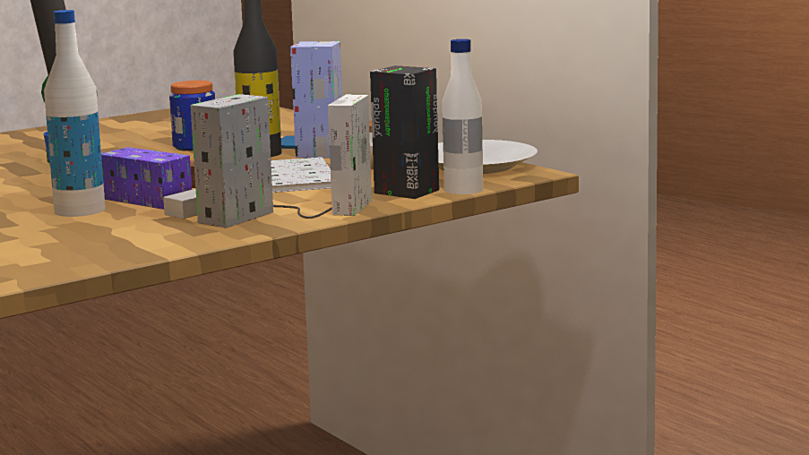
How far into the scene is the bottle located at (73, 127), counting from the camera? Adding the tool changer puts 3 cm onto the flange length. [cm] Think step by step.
Physical span ≈ 7.4 cm
Edges: (46, 115), (96, 111)
Span in the image = √((96 - 46)² + (115 - 111)²) = 50 px
Focal length ≈ 1370 px
Depth = focal length · physical span / span in the image = 1370 · 7.4 / 50 = 202.8 cm
